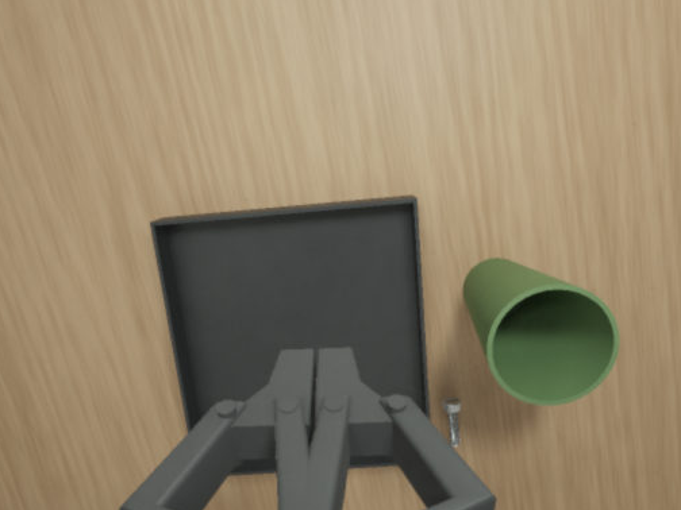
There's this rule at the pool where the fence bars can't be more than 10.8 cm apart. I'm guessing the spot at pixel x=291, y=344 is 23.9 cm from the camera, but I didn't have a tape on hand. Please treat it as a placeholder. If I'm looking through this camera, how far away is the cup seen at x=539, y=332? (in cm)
33.5 cm
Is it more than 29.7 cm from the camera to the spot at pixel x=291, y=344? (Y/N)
Y
